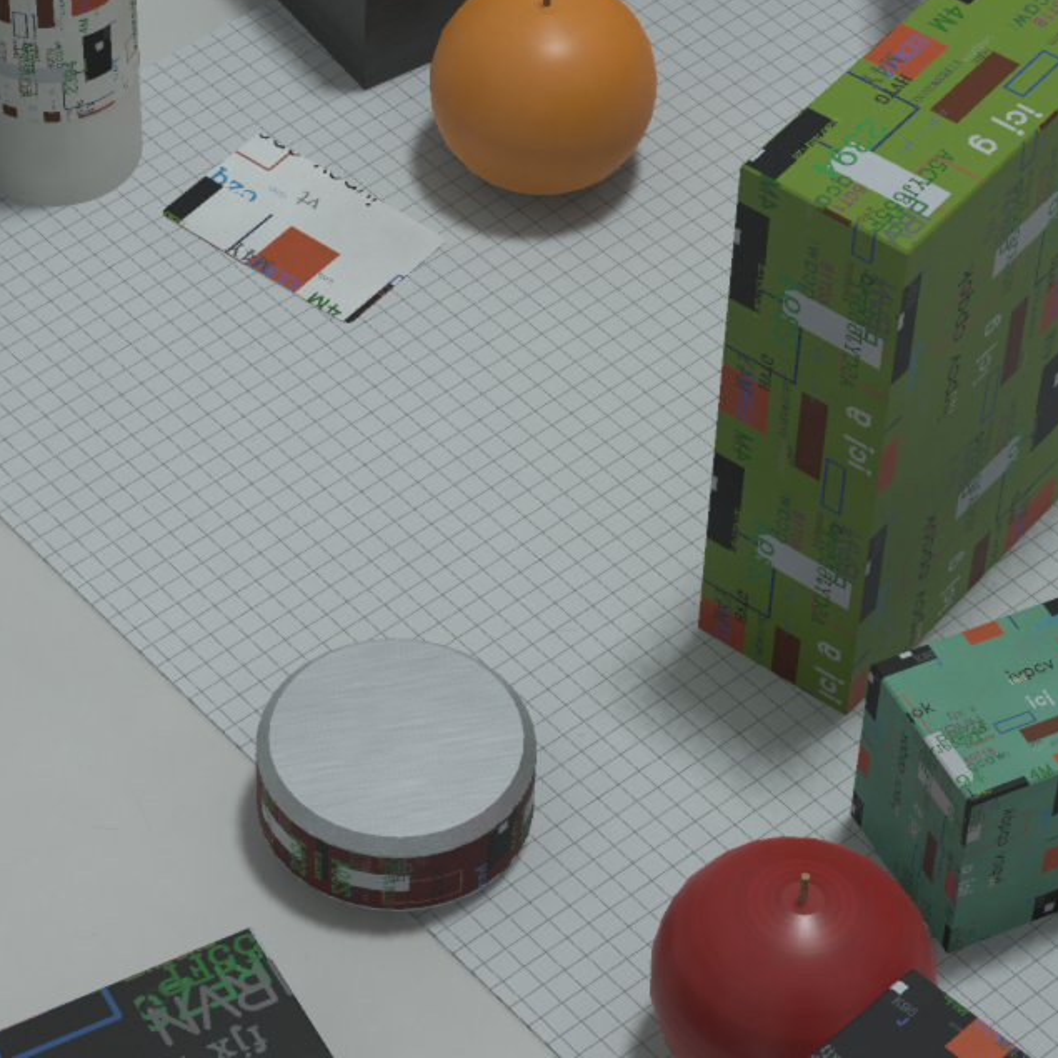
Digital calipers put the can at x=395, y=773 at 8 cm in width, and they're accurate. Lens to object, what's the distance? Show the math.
True span = 8.0 cm, as given
Opposite edges: (257, 774), (533, 774)
Span in the image = 533 - 257 = 276 px
Focal length ~ 4370 px
Depth = focal length * true span / span in the image = 4370 * 8.0 / 276 = 126.7 cm
